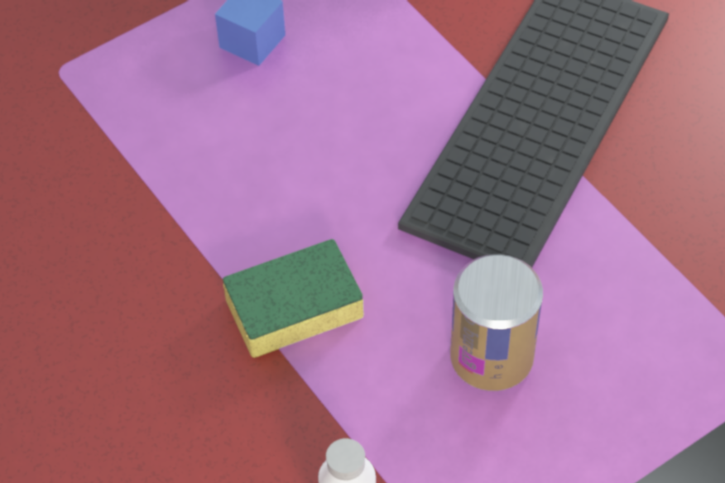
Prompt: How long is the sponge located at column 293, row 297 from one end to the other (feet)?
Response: 0.4

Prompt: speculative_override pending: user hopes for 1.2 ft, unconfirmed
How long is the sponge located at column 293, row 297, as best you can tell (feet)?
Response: 0.4

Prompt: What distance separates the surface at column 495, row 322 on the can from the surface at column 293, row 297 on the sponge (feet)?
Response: 0.7

